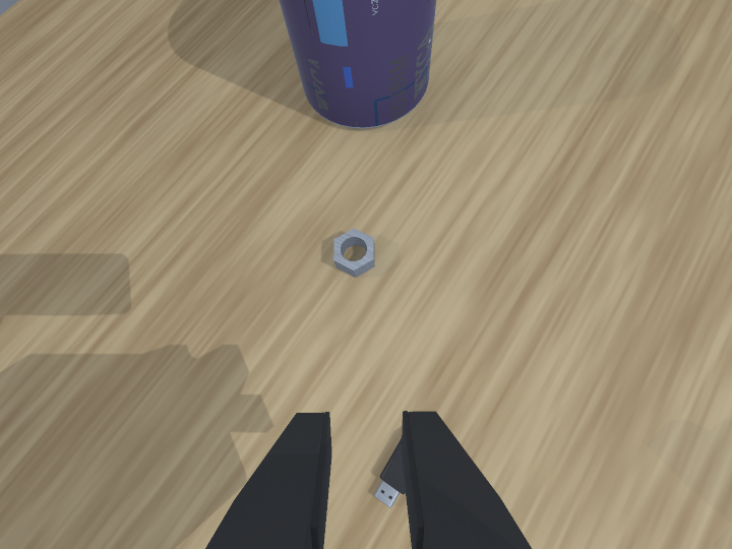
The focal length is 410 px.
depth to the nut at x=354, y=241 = 20.3 cm
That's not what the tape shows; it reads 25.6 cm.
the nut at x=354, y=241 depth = 25.6 cm
